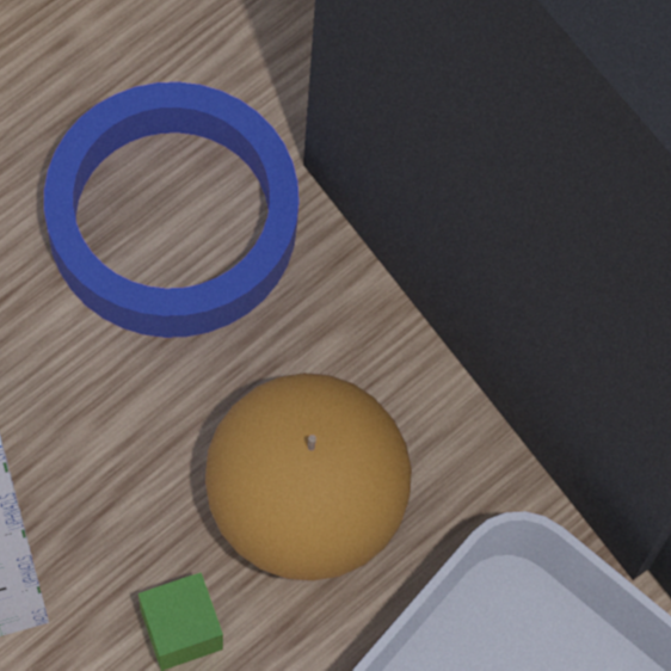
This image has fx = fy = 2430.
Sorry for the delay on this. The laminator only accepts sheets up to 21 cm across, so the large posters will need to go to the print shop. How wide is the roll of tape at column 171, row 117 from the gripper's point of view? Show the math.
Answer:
Depth ≈ 93.3 cm
Opposite edges: (44, 210), (297, 210)
Size in the image = 297 − 44 = 253 px
Actual size = depth × size in the image / focal length = 93.3 × 253 / 2430 = 9.7 cm
